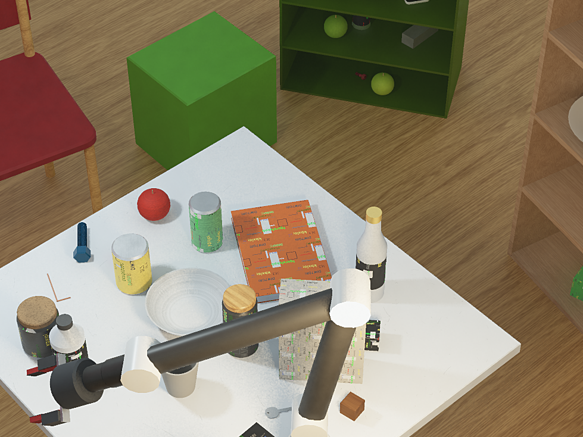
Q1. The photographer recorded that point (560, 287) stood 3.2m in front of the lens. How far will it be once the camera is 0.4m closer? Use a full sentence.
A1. Going by the figure you gave, it's 2.8m.

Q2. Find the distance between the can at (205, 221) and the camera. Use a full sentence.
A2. The can at (205, 221) is at a depth of 2.37m.

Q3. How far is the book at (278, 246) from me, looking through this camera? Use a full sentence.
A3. Measured from the camera, the book at (278, 246) is 2.42m away.

